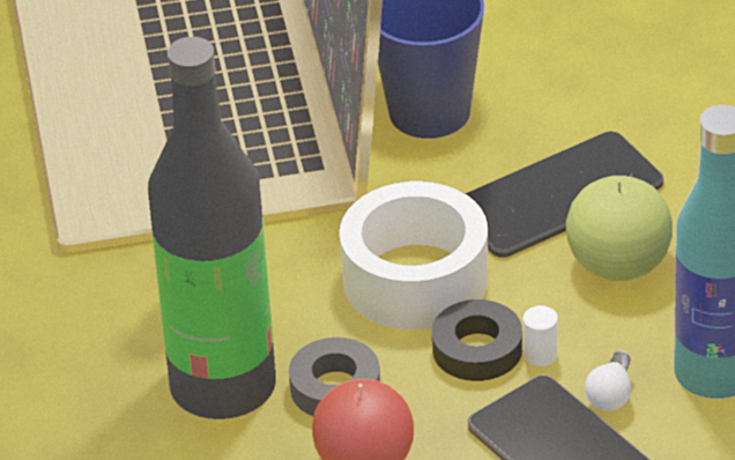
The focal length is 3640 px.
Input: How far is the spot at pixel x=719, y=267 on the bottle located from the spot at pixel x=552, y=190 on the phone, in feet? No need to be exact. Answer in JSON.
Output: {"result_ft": 1}
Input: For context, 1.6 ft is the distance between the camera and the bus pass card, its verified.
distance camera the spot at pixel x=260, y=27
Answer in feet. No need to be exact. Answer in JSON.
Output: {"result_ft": 9}
